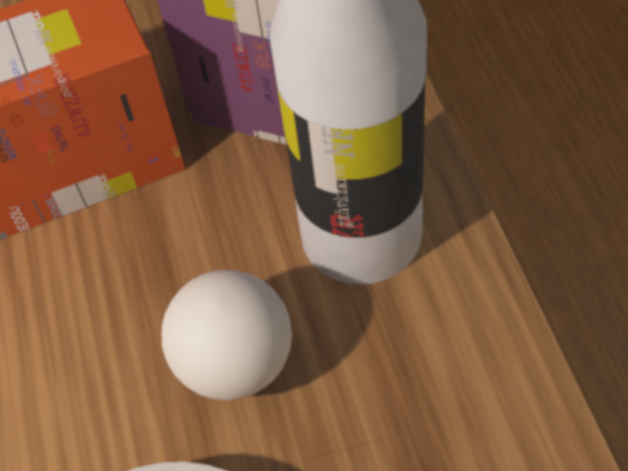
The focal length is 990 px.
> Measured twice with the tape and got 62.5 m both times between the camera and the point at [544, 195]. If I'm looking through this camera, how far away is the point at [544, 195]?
It looks closer to 62.5 inches, so I'd double-check that 62.5 m.
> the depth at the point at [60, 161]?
~18.9 inches.
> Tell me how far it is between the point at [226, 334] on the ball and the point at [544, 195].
~49.4 inches.
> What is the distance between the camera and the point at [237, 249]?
~19.4 inches.
